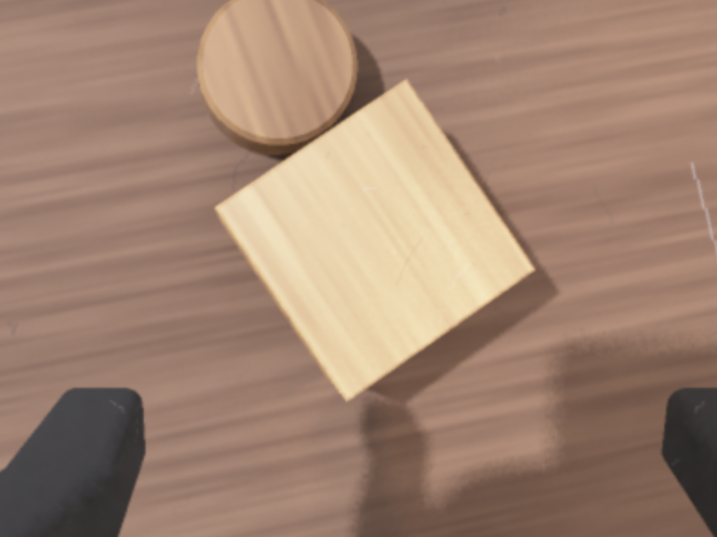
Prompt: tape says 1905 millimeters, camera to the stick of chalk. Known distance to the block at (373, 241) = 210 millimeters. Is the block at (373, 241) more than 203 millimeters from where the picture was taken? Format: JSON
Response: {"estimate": true}

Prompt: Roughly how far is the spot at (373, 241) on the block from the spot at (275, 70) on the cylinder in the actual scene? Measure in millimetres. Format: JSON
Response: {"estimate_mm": 51}

